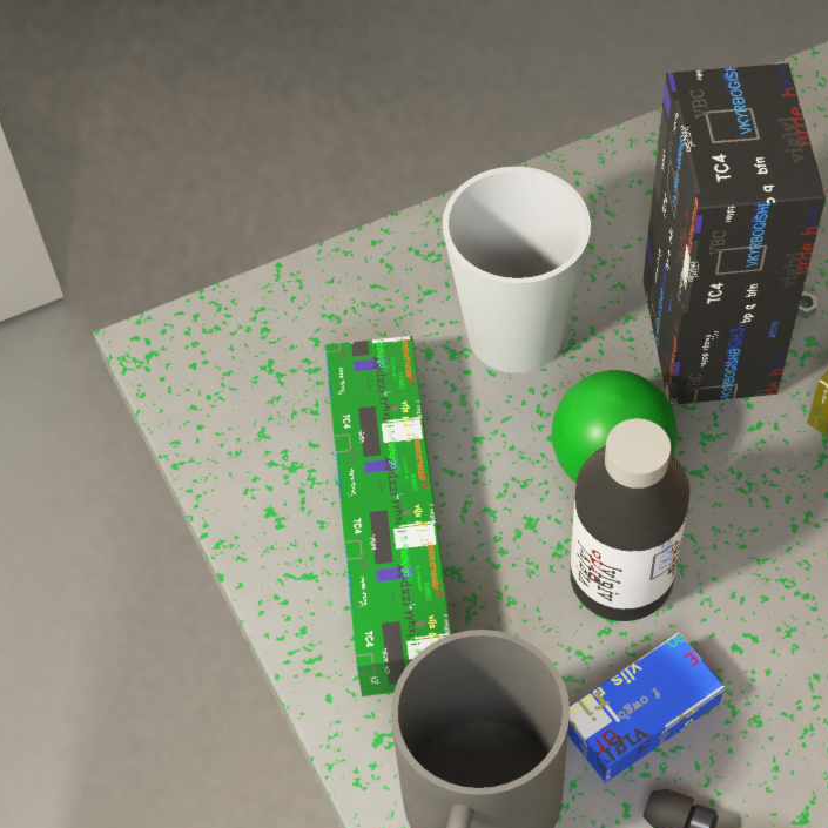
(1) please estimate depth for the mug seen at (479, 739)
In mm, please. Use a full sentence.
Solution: In camera coordinates, the mug seen at (479, 739) has a depth of 862 mm.
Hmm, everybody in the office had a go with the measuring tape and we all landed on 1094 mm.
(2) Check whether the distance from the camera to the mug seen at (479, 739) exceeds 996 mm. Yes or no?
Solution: Yes
